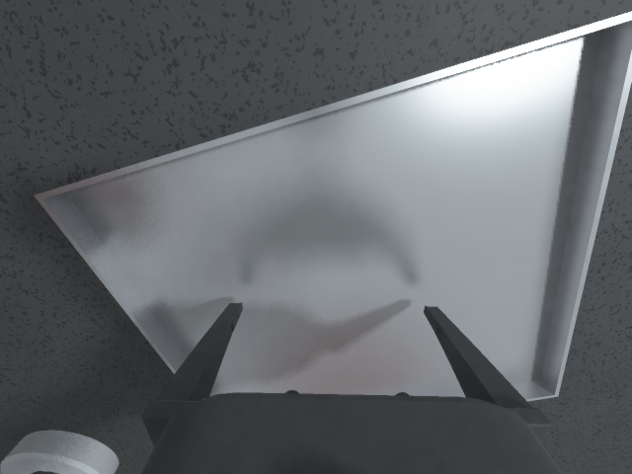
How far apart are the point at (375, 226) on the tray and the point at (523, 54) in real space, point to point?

9.6 cm.

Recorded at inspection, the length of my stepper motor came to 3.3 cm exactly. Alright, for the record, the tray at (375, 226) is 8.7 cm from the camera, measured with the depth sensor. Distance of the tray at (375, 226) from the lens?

8.7 cm.

